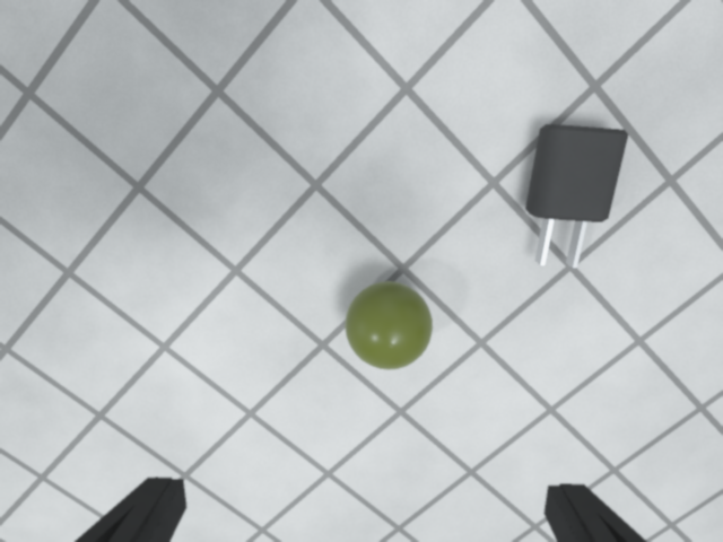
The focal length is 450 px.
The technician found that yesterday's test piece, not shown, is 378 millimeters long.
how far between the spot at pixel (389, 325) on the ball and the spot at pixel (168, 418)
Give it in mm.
Approximately 121 millimeters.

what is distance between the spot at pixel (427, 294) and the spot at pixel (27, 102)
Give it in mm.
Close to 169 millimeters.

